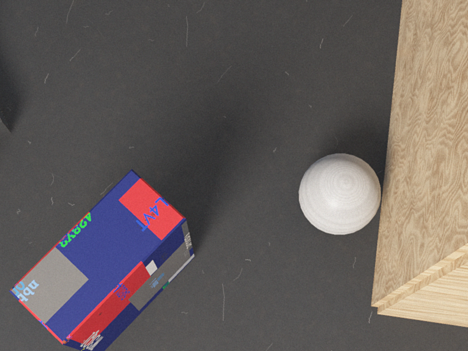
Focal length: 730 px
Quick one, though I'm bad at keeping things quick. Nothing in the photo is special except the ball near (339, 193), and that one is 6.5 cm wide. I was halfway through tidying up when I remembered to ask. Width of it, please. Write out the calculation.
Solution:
Physical span ≈ 6.5 cm (given)
Answer: 6.5 cm
